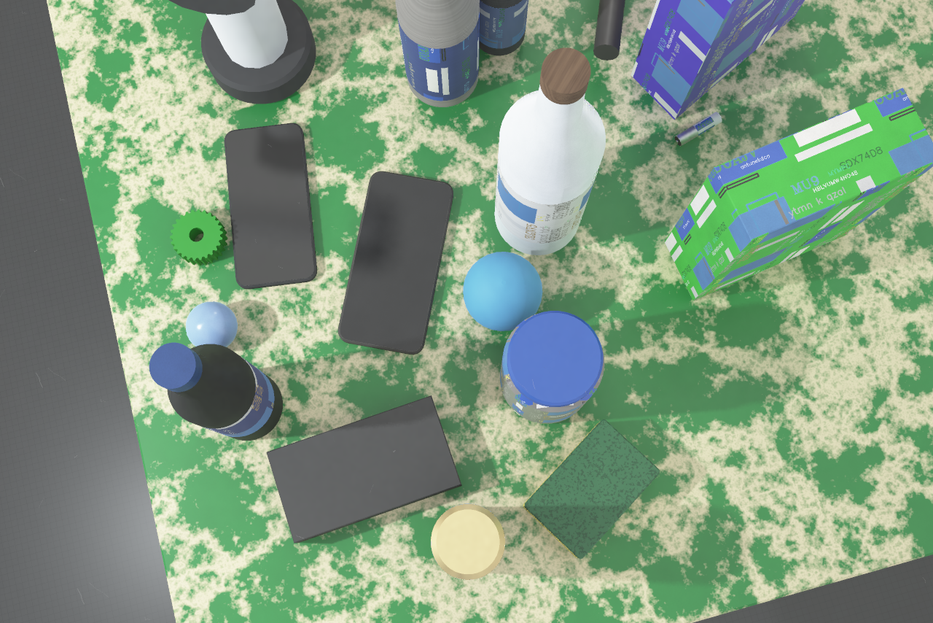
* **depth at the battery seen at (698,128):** 94.3 cm
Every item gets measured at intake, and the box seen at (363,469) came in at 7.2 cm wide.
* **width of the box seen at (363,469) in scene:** 7.2 cm
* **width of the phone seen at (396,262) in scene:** 7 cm
